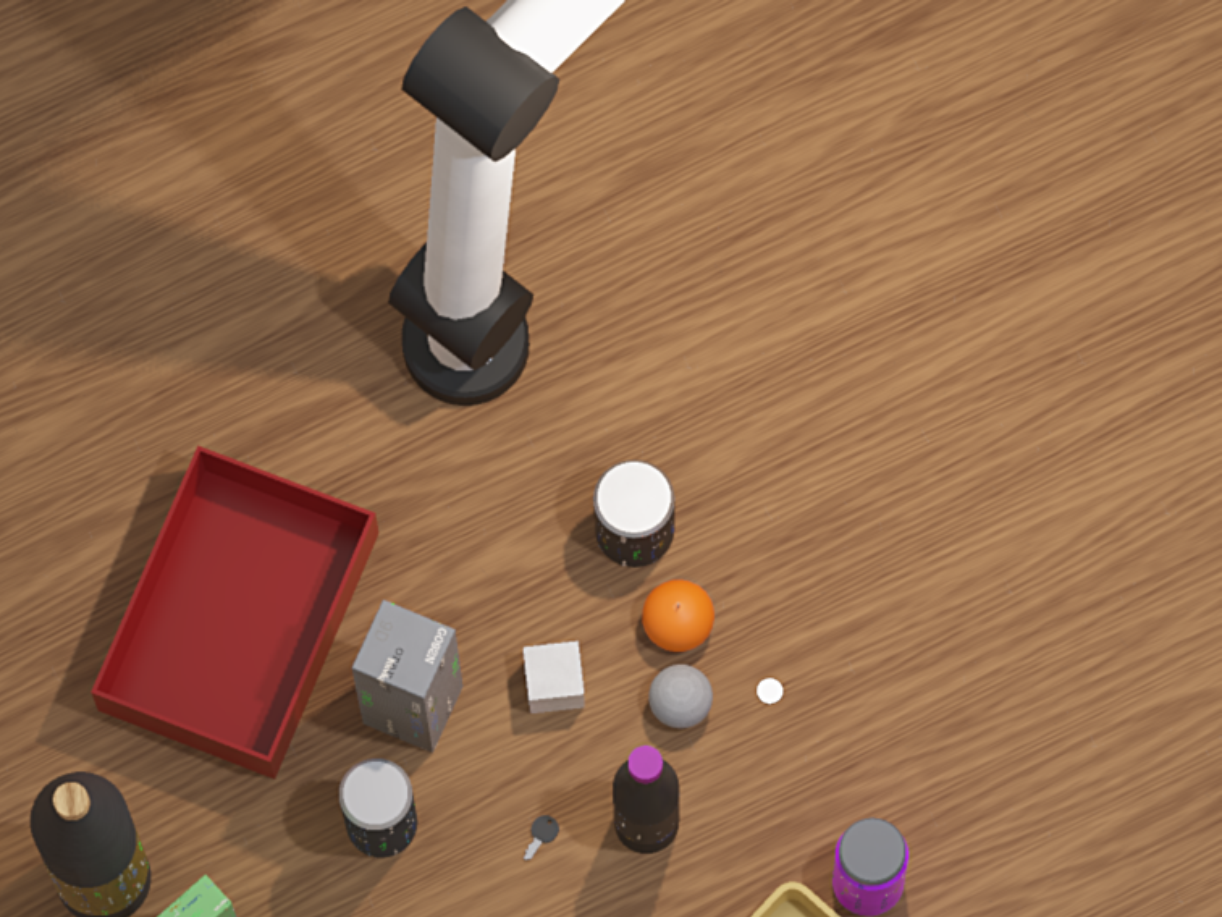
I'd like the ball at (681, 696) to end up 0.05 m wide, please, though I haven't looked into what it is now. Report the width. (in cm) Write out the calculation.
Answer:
Depth ≈ 549.6 cm
Opposite edges: (650, 696), (712, 696)
Size in pixels = 712 - 650 = 62 px
Focal length ≈ 6010 px
Actual size = depth · size in pixels / focal length = 549.6 · 62 / 6010 = 5.7 cm
